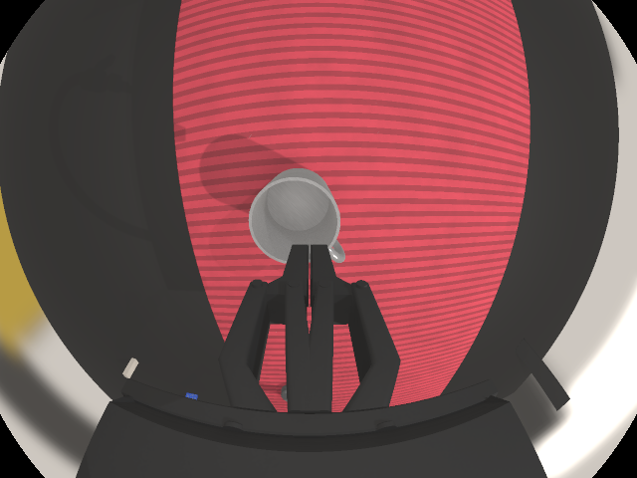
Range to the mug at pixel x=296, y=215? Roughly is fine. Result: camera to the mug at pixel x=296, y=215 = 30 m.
I think there's been a mix-up: it looks like 30 cm, not 30 m.
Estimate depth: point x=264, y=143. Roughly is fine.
Point x=264, y=143 sits about 27 cm away.
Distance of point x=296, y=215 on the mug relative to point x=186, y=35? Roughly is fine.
It's about 32 cm.
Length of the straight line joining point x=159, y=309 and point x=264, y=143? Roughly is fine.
Straight line: 174 cm.
